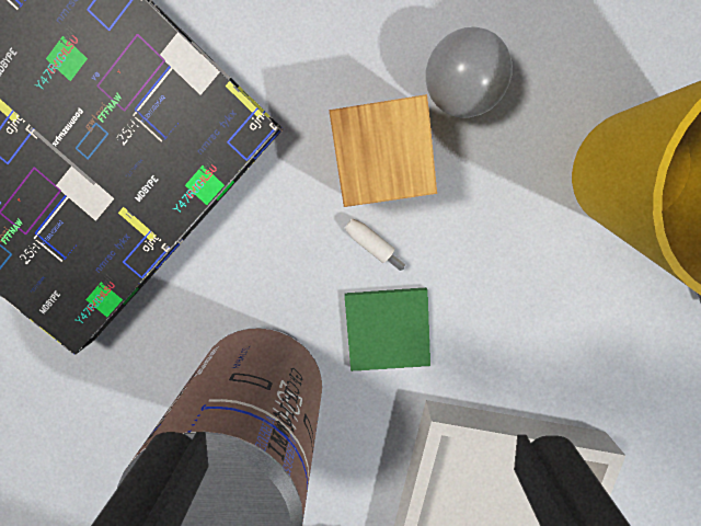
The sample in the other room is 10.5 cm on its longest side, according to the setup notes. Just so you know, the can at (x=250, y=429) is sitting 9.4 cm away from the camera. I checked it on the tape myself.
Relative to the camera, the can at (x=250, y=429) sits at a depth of 9.4 cm.
